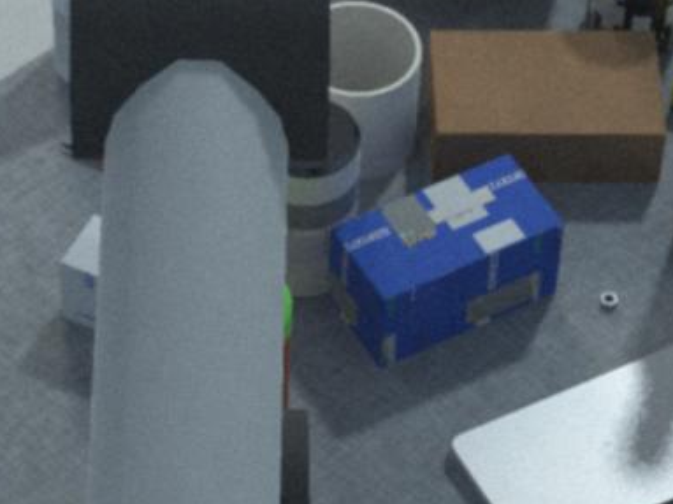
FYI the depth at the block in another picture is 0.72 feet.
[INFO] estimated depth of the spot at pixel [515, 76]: 7 feet
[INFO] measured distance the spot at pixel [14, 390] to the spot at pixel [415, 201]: 1 foot
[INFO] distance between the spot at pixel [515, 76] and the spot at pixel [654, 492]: 1 foot
